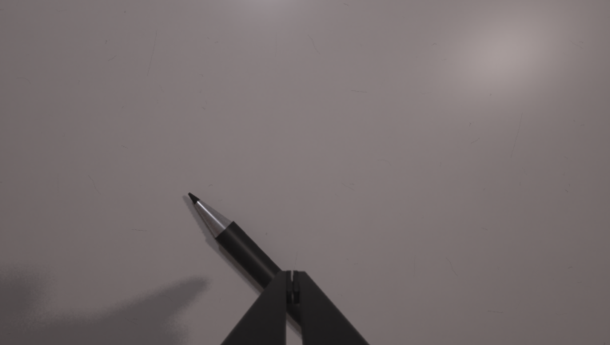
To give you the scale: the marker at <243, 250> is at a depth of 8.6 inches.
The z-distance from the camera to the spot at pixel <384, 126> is 9.1 inches.
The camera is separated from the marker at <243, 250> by 8.6 inches.
